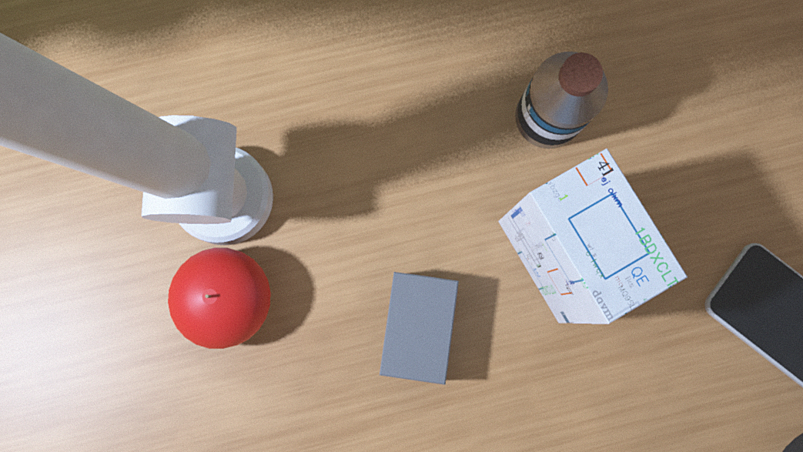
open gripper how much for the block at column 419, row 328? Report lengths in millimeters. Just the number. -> 52
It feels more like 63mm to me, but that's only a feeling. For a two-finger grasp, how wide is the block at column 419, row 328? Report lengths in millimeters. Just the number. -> 52
